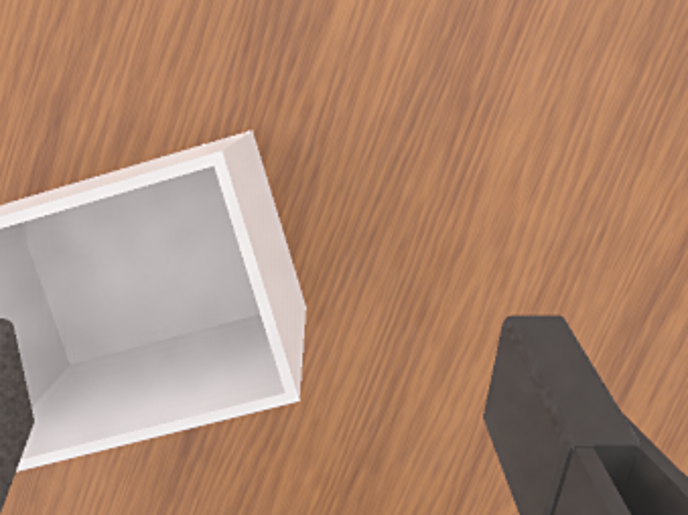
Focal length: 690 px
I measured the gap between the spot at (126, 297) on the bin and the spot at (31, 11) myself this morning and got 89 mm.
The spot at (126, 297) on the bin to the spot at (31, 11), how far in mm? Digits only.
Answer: 89
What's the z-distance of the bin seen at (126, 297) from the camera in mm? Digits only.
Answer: 205
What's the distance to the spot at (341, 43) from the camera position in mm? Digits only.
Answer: 191
